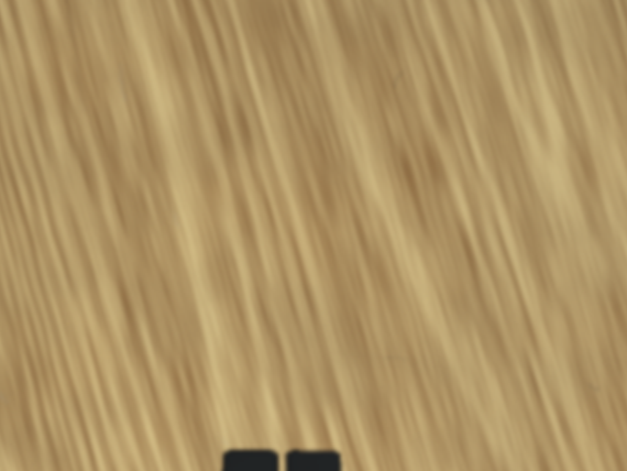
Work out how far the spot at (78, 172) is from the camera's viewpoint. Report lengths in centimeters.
27.4

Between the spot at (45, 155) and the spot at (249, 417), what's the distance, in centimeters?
11.3

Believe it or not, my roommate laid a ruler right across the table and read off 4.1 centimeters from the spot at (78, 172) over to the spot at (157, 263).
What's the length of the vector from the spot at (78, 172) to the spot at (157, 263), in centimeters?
4.1

